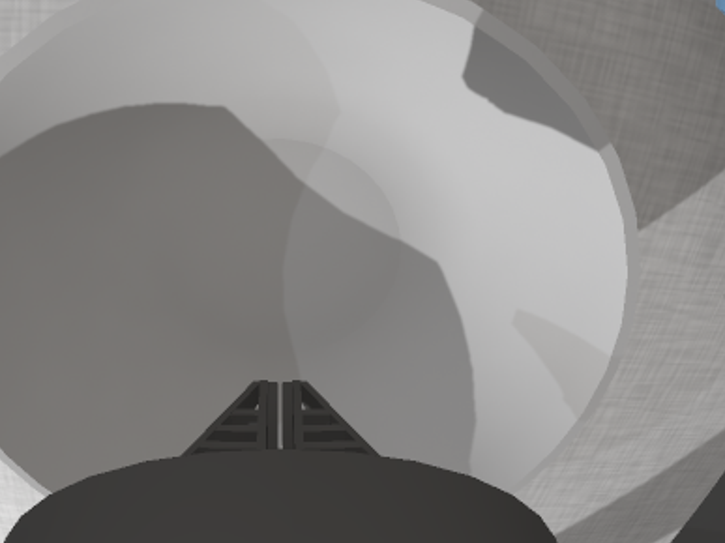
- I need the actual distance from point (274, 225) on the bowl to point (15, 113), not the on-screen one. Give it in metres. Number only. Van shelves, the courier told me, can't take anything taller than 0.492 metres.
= 0.069
